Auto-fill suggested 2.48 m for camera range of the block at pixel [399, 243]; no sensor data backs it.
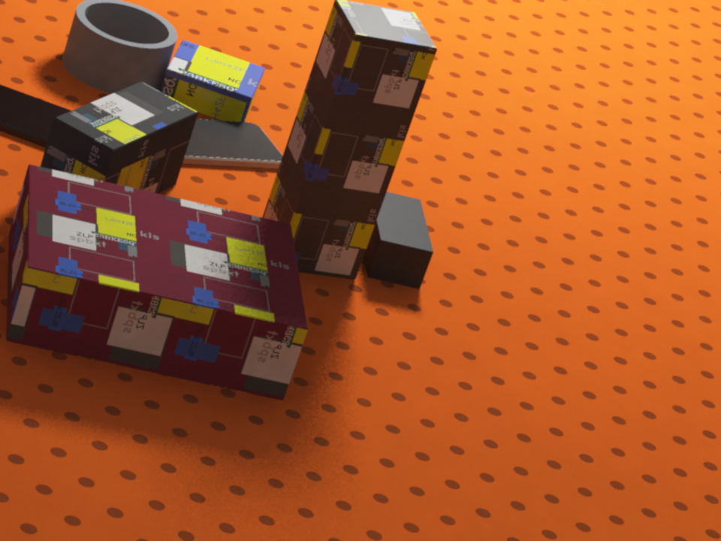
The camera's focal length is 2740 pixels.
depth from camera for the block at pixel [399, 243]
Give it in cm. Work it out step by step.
True size ≈ 5.1 cm
Edges: (372, 230), (432, 252)
Size in the image = sqrt((432 - 372)^2 + (252 - 230)^2) = 64 px
Distance from the camera = focal length * true size / size in the image = 2740 * 5.1 / 64 = 218.3 cm
